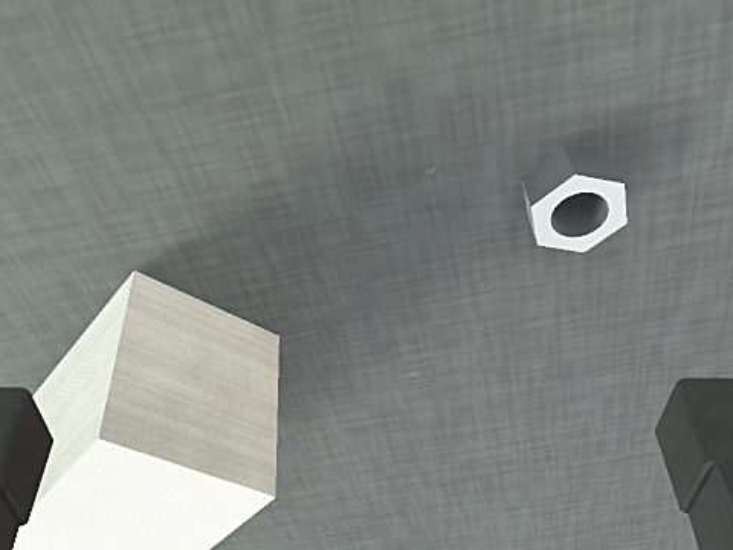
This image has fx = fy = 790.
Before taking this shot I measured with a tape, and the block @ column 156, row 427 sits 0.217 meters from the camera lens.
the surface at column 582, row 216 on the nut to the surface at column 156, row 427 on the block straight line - 0.137 meters
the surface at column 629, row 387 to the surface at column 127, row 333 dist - 0.191 meters
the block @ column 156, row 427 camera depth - 0.217 meters
